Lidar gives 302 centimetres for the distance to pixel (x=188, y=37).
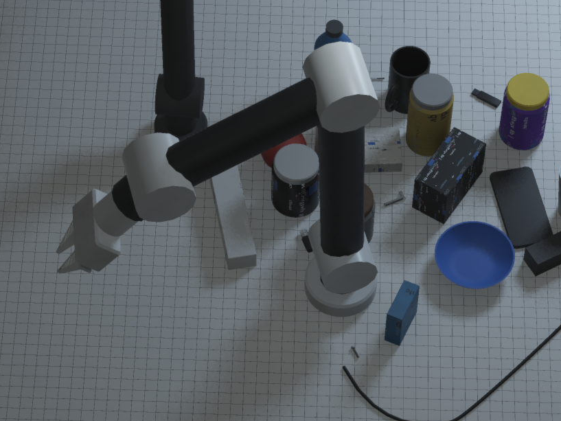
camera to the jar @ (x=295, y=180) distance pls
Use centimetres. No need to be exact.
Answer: 307 centimetres.
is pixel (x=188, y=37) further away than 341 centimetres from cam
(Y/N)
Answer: N.
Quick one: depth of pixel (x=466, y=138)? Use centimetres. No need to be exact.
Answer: 313 centimetres.
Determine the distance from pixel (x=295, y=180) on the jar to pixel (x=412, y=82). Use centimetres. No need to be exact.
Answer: 22 centimetres.
